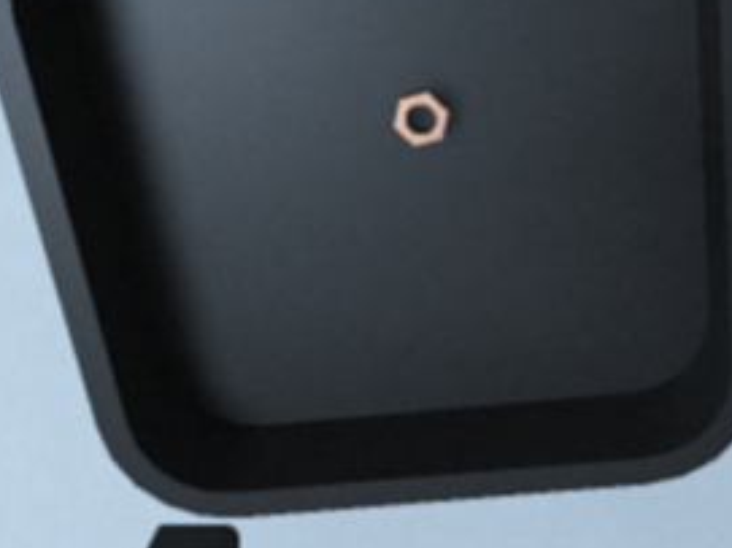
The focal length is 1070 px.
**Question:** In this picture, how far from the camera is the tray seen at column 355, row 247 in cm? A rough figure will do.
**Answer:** About 23 cm.

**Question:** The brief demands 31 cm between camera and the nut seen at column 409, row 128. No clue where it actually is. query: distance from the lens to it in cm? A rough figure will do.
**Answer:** About 22 cm from the camera.

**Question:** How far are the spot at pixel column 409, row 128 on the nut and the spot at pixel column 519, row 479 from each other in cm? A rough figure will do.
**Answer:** roughly 8 cm

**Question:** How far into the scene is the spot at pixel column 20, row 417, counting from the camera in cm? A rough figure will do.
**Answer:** Close to 26 cm.

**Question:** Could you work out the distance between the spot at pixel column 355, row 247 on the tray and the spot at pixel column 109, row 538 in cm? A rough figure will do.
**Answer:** Approximately 10 cm.

